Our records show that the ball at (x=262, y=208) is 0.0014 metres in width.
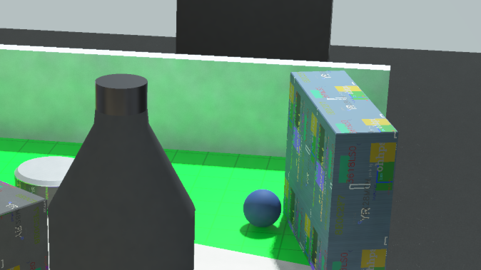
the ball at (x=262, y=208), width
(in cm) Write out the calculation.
0.0014 metres can't be right, so I'll go by the picture.
Depth ≈ 130.8 cm
Edge pixels: (248, 194), (275, 221)
Span in the image = √((275 - 248)² + (221 - 194)²) = 38 px
Focal length ≈ 1270 px
Physical span = depth × span in the image / focal length = 130.8 × 38 / 1270 = 3.9 cm
